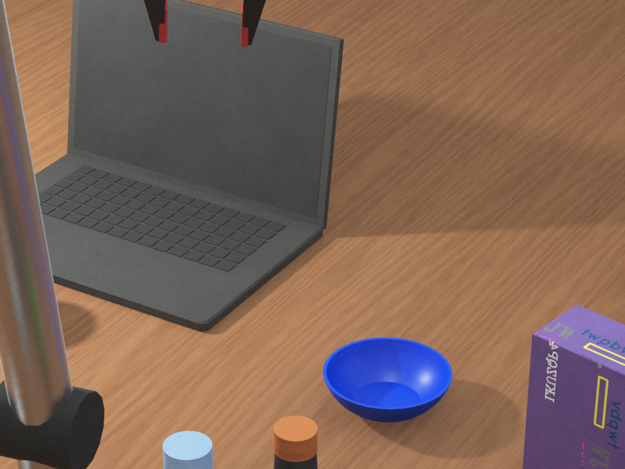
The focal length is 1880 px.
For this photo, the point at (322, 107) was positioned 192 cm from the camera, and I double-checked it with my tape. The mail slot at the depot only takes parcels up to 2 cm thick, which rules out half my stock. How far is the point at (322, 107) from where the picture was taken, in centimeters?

192

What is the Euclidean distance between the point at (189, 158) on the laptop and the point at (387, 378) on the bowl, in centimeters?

42

